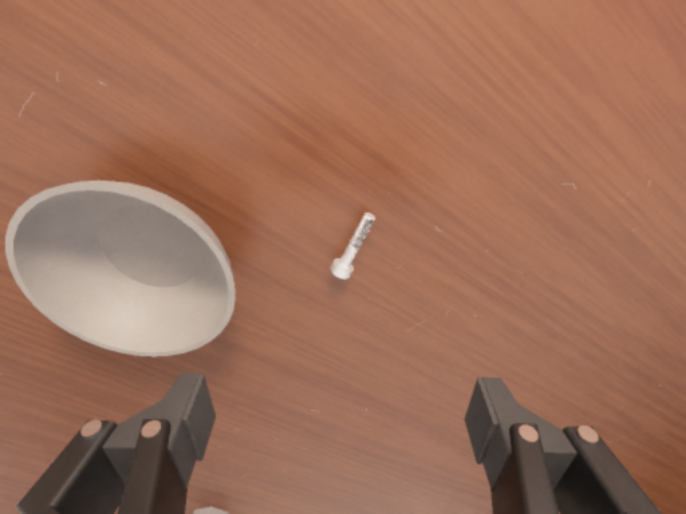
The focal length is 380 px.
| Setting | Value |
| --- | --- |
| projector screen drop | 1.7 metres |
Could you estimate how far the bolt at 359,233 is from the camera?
0.187 metres.
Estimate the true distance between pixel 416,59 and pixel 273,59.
0.056 metres.
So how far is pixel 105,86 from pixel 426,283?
0.177 metres.
